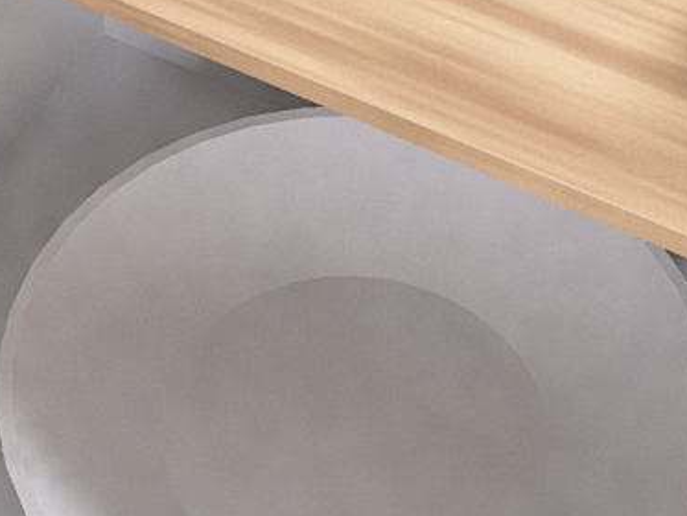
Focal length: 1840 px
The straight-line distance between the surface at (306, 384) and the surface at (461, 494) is 40 millimeters.
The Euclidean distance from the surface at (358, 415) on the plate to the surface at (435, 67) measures 80 millimeters.
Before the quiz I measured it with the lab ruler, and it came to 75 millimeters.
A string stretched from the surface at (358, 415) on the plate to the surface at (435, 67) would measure 75 millimeters.
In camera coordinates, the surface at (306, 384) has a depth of 361 millimeters.
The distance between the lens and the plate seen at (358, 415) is 357 millimeters.
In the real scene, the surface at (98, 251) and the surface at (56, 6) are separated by 66 millimeters, point to point.
